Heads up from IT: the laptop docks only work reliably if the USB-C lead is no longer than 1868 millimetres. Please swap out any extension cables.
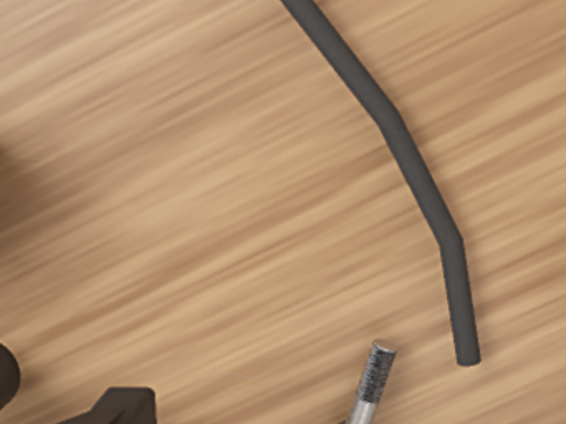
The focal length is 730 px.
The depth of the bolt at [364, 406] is 162 millimetres.
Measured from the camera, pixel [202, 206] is 165 millimetres away.
